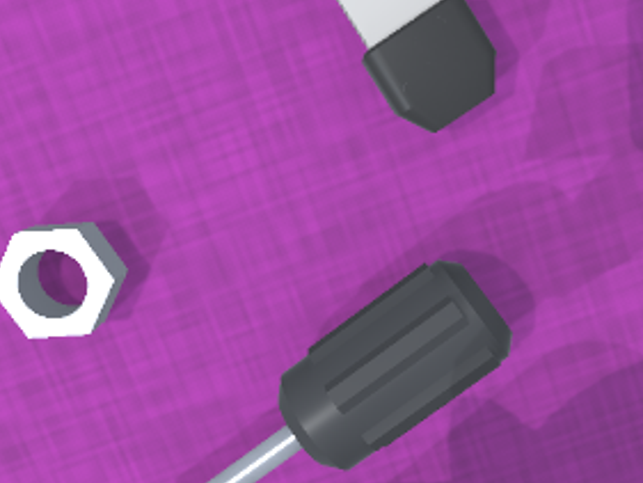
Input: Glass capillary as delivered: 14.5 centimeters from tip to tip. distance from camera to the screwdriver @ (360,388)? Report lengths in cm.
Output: 13.6 cm.
